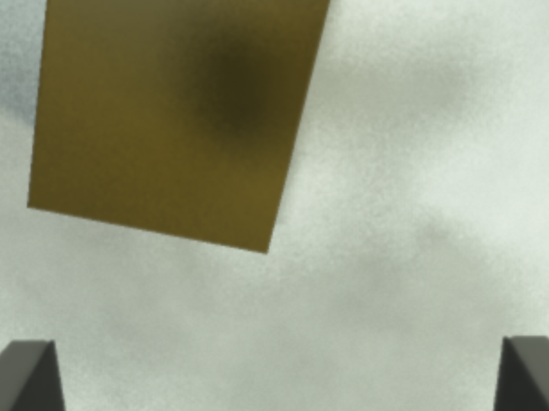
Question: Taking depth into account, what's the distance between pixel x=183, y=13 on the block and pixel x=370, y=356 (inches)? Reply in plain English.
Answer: I get 5.2 inches.

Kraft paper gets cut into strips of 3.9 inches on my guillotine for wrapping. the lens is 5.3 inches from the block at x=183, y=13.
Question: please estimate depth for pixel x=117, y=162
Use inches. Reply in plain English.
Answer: The depth is 5.7 inches.

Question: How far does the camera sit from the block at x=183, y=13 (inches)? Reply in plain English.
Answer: The answer is 5.3 inches.

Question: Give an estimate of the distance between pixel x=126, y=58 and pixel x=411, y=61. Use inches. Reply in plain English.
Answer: It comes to 3.2 inches.

